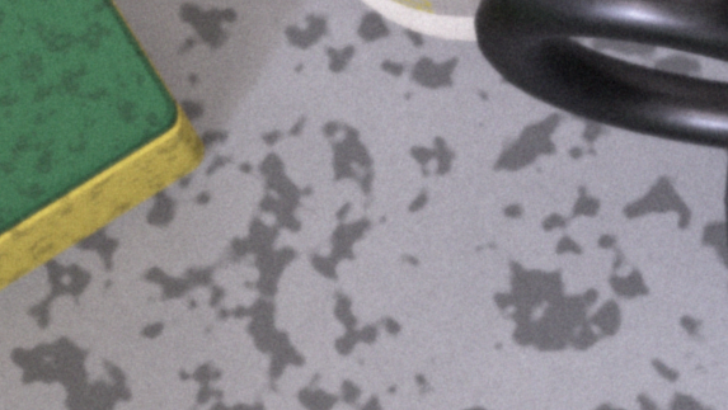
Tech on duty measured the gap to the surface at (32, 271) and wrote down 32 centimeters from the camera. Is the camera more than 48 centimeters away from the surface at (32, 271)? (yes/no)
no
